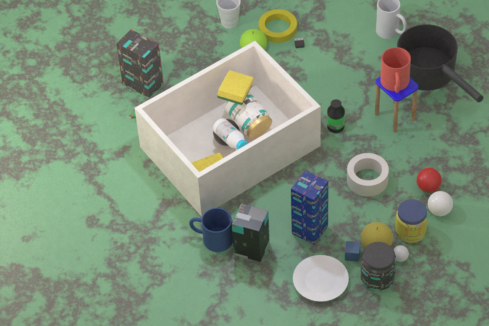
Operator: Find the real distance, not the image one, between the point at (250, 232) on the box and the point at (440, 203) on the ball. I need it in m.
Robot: 0.52
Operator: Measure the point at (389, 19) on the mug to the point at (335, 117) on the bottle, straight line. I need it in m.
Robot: 0.39
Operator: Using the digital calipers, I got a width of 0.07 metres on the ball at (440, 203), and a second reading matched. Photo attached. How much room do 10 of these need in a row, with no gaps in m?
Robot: 0.7
